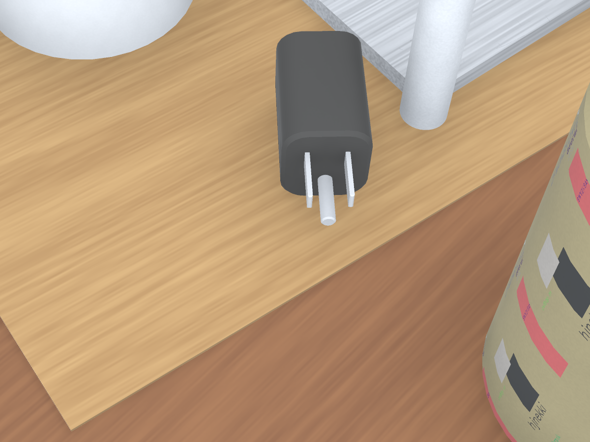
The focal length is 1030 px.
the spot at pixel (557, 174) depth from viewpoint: 23 cm
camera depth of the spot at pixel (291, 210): 33.6 cm
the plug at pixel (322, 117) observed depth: 31.6 cm
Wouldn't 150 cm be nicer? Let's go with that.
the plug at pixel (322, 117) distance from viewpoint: 31.6 cm
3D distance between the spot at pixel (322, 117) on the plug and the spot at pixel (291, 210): 3.7 cm
